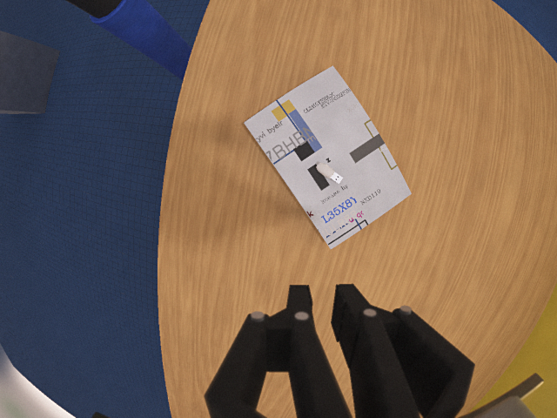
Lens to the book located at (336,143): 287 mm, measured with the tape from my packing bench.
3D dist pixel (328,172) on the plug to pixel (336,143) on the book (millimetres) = 41
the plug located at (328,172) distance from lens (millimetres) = 282
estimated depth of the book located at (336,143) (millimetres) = 287
